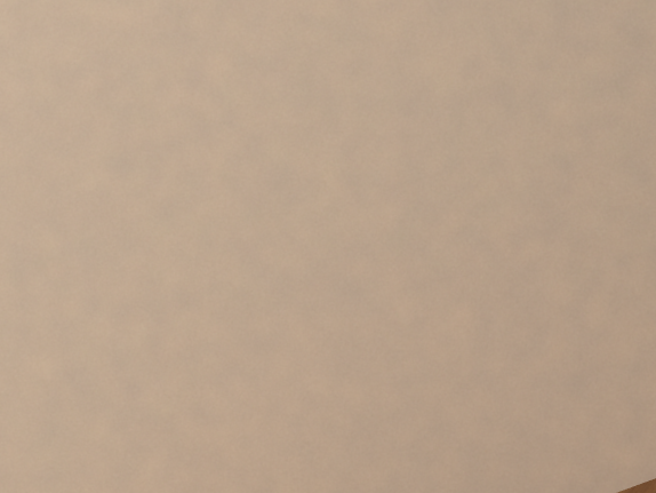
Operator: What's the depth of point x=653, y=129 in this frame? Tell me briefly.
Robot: Somewhere near 5.3 feet.
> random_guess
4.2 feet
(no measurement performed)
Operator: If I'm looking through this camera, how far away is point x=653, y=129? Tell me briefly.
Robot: Somewhere near 5.3 feet.
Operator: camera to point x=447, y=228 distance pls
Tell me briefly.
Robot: Depth: 5.1 feet.
